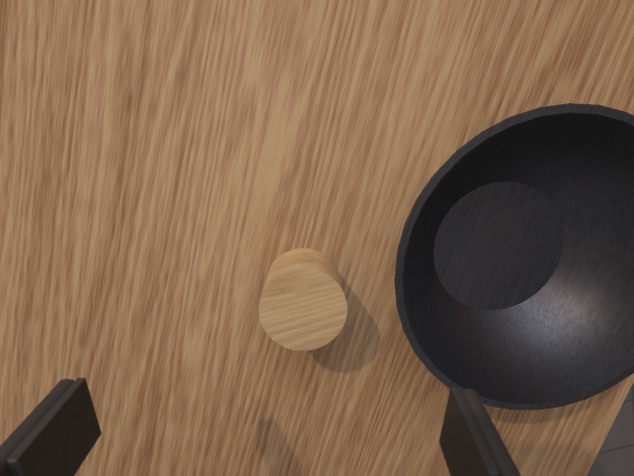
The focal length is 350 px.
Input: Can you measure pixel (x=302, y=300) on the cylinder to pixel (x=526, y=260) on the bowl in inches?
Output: About 4 in
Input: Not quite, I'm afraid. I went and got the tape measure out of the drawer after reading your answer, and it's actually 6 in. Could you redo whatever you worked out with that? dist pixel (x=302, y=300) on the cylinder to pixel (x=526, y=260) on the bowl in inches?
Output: 6 in
